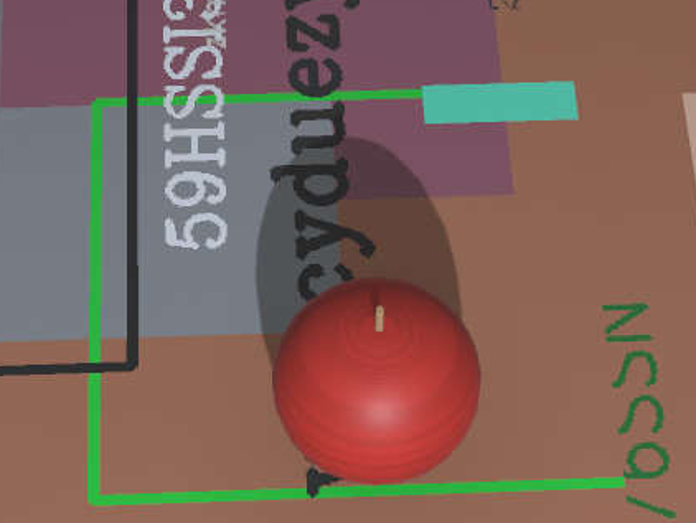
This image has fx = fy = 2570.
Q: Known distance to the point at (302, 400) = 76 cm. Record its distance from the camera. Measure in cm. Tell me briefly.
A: 76 cm from the camera.
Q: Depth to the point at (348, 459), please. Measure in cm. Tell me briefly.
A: That's 76 cm.
